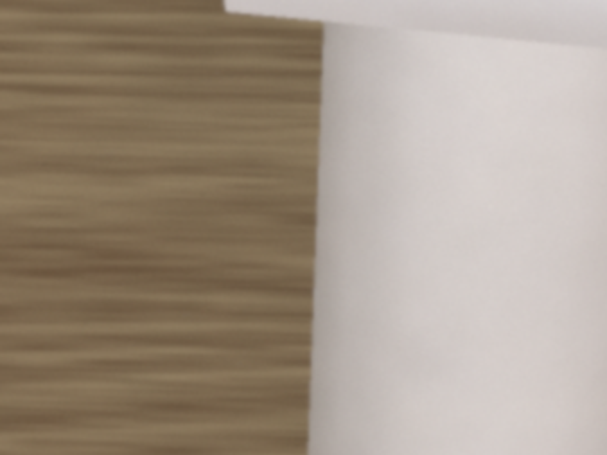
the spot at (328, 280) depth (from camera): 1120 mm
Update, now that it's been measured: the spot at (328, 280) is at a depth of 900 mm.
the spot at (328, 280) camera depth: 900 mm
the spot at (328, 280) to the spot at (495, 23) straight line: 92 mm
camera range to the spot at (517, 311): 878 mm
